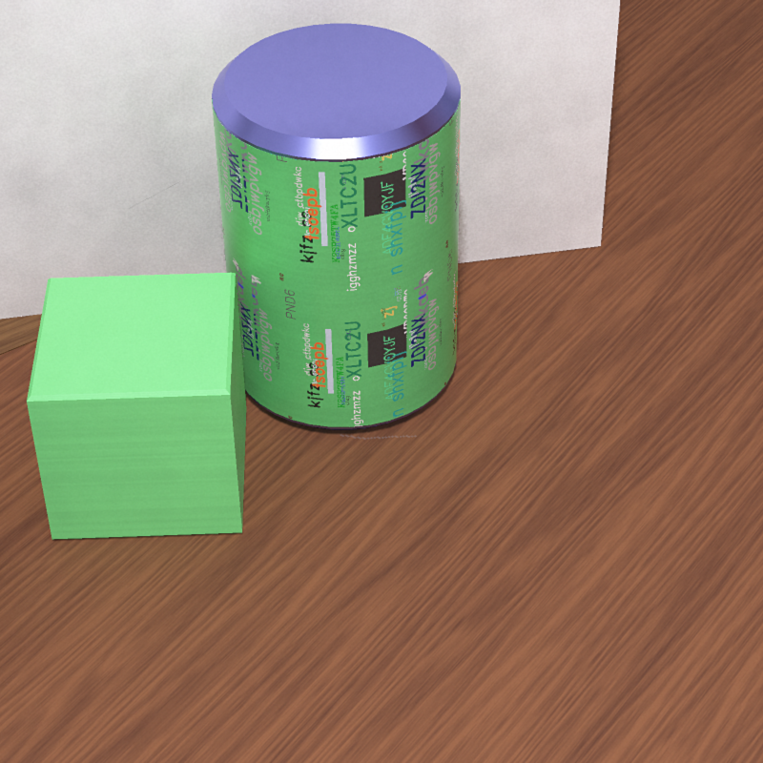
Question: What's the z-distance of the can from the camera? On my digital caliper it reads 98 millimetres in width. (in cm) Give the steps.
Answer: Actual size = 9.8 cm (as stated)
Opposite edges: (222, 226), (458, 226)
Size in pixels = 458 - 222 = 236 px
Focal length ≈ 1820 px
Depth = focal length × actual size / size in pixels = 1820 × 9.8 / 236 = 75.6 cm
